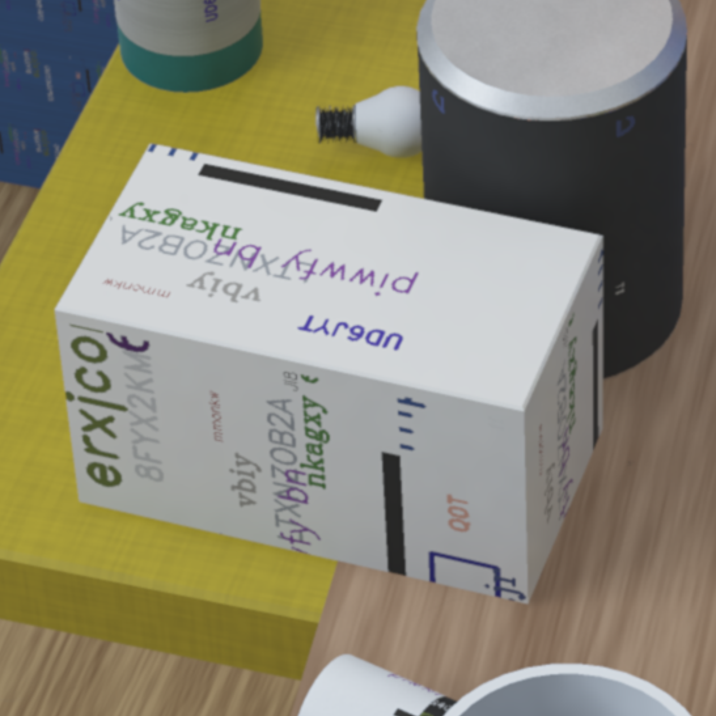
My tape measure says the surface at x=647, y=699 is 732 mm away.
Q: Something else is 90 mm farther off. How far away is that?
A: 822 mm
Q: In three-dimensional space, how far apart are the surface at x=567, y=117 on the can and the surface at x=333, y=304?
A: approximately 60 mm
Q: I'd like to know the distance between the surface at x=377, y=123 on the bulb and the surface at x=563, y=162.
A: approximately 103 mm
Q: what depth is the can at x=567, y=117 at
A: approximately 829 mm
